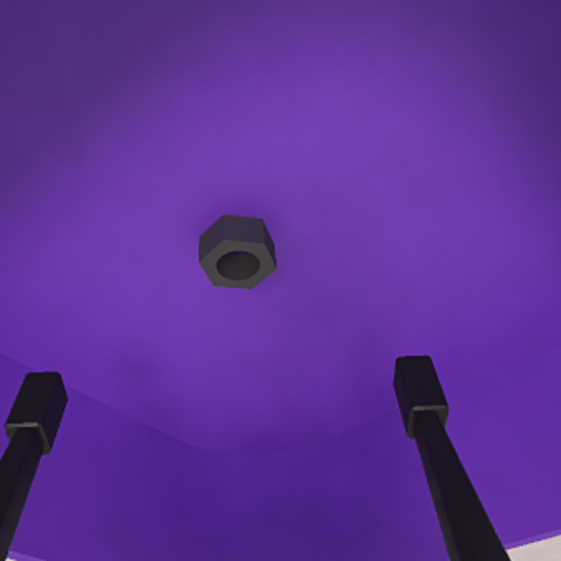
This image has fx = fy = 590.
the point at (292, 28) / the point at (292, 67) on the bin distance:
1 centimetre.
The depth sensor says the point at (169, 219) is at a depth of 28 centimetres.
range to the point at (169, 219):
28 centimetres.
